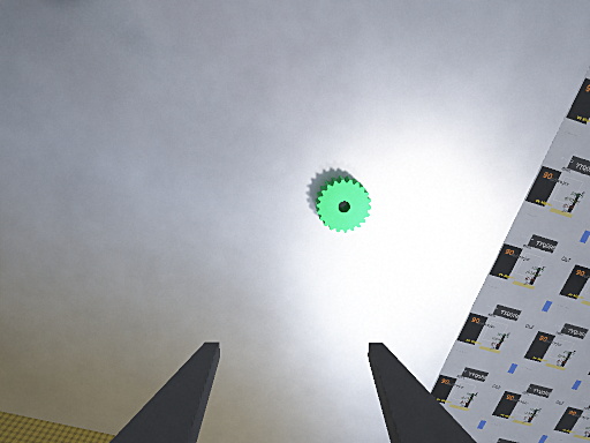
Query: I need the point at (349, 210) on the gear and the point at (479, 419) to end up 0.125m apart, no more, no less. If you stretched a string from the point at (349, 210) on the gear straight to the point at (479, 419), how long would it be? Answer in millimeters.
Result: 1589
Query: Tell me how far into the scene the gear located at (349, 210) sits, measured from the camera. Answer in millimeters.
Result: 346
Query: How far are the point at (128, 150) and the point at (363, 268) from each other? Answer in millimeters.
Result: 243
